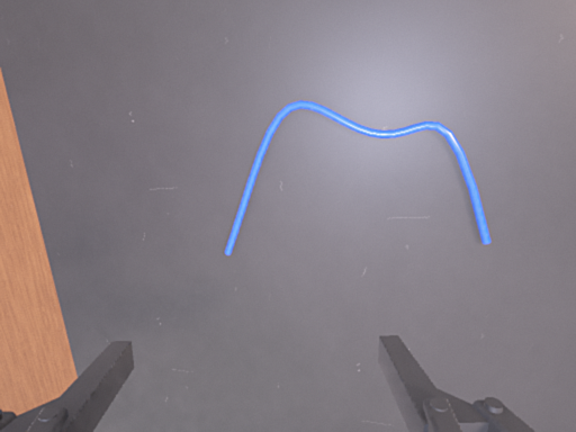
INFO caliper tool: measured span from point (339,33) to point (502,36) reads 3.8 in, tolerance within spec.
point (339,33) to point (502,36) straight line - 3.8 in
